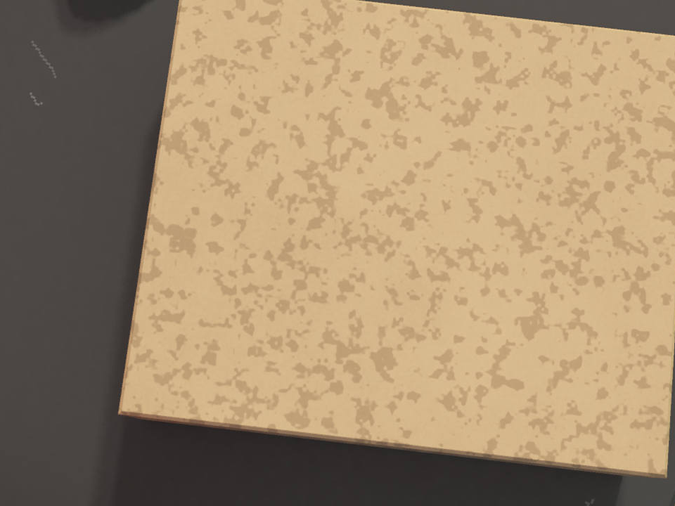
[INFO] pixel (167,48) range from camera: 29.9cm
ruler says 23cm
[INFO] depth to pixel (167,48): 23cm
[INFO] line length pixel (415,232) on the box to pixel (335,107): 2.7cm
